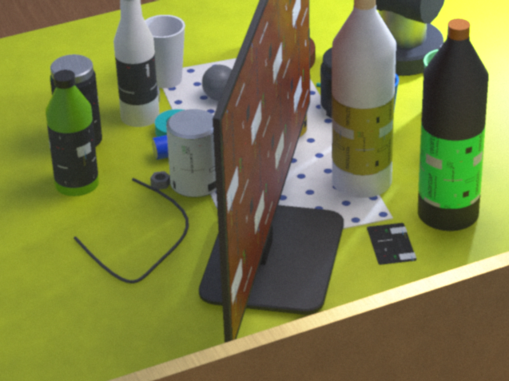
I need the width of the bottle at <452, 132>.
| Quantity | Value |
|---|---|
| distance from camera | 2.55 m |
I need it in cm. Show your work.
Depth ≈ 255.0 cm (your figure)
Edges: (421, 123), (485, 126)
Apparent span = √((485 − 421)² + (126 − 123)²) = 64 px
Focal length ≈ 1570 px
Real span = depth × apparent span ÷ focal length = 255.0 × 64 ÷ 1570 = 10.4 cm
